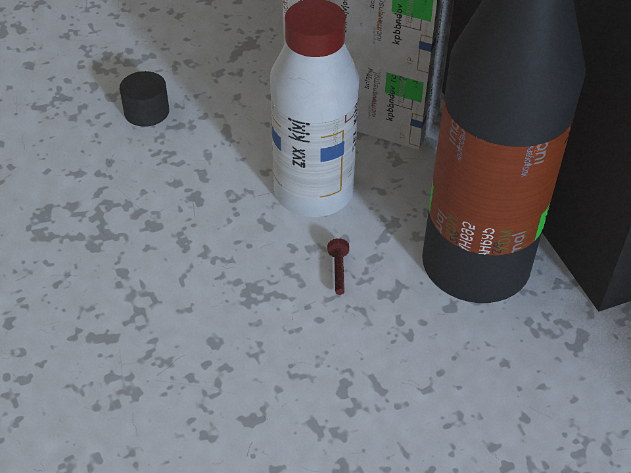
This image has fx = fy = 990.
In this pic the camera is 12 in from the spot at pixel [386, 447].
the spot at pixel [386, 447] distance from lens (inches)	12
